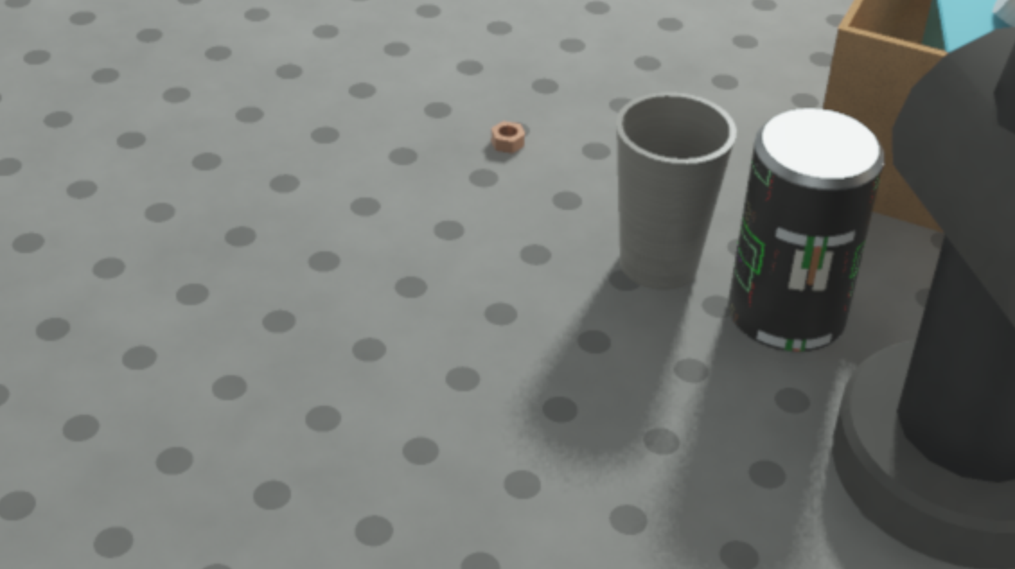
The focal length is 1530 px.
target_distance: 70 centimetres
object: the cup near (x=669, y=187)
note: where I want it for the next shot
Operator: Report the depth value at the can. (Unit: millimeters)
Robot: I'd say 781 millimetres.
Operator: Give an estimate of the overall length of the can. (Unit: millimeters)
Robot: Roughly 132 millimetres.
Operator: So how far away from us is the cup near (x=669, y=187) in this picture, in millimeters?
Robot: 822 millimetres from the camera.
